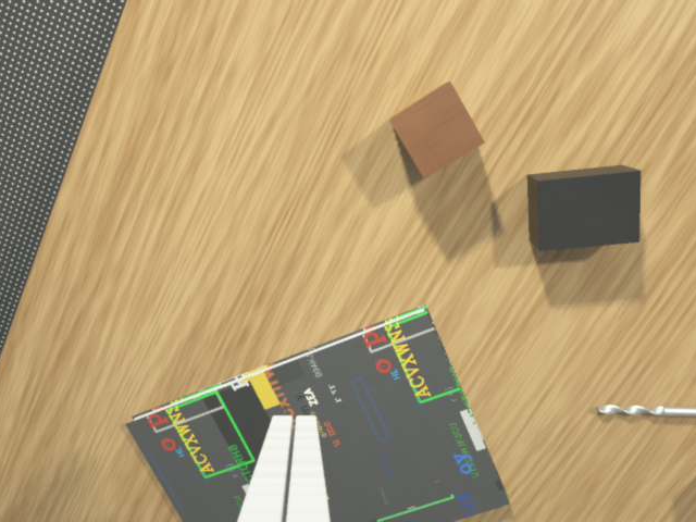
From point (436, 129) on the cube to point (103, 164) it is 0.18 meters.
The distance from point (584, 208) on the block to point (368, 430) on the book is 0.17 meters.
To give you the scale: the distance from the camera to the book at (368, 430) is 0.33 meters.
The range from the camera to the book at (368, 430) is 0.33 meters.
